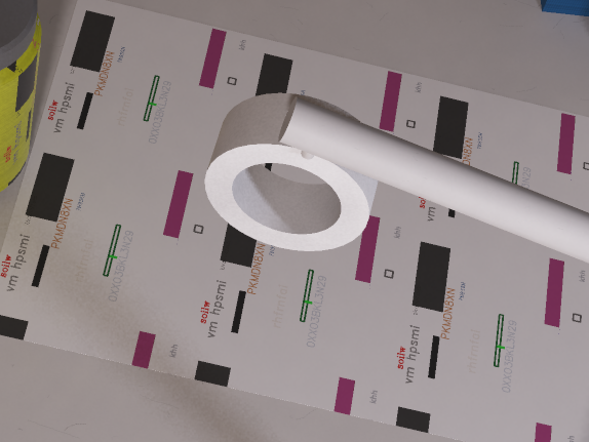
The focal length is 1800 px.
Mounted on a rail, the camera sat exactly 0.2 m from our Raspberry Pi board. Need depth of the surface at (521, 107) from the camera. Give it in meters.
0.949
